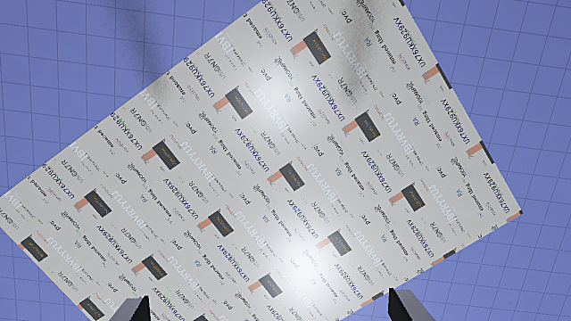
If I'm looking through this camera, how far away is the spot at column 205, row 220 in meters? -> 0.251
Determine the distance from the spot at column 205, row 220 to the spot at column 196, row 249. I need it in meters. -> 0.023
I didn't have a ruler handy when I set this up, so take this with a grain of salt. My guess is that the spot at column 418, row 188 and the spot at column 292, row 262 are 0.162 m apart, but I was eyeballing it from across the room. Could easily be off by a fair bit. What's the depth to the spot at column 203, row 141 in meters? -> 0.237
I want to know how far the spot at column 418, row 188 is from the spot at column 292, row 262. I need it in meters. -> 0.1
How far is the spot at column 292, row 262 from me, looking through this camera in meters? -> 0.26
